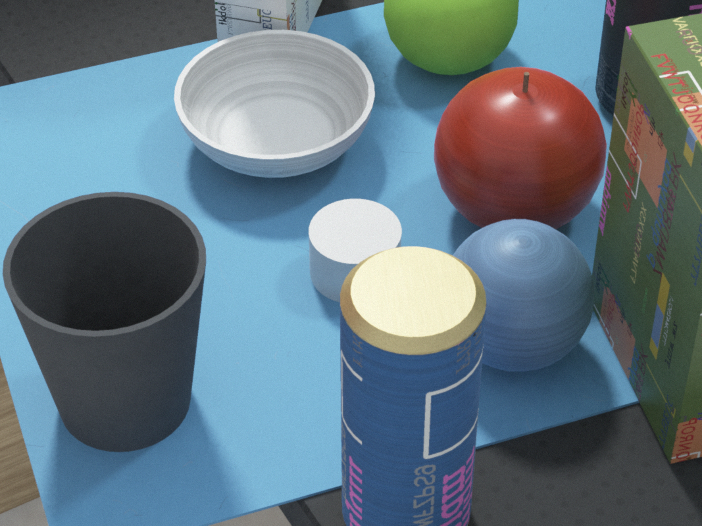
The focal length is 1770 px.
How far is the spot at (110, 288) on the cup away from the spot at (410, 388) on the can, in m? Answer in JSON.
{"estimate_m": 0.187}
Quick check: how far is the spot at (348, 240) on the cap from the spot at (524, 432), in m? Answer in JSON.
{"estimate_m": 0.121}
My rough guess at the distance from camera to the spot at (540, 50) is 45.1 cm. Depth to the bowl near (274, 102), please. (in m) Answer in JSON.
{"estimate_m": 0.911}
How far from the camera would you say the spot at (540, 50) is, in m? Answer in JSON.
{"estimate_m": 0.946}
